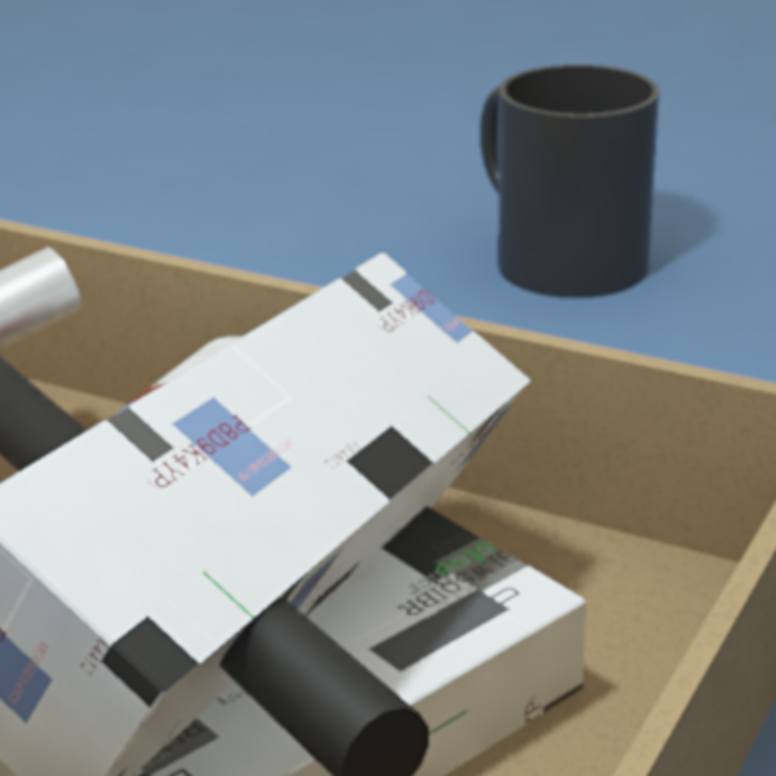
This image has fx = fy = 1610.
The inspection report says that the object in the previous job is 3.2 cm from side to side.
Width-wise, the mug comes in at 8.3 cm.
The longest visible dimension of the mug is 11.8 cm.
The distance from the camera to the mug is 75.2 cm.
